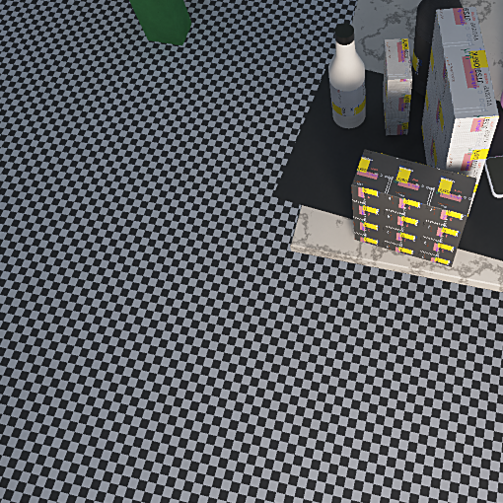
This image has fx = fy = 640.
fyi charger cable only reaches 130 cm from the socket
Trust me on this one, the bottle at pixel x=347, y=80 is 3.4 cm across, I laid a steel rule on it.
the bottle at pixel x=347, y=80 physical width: 3.4 cm
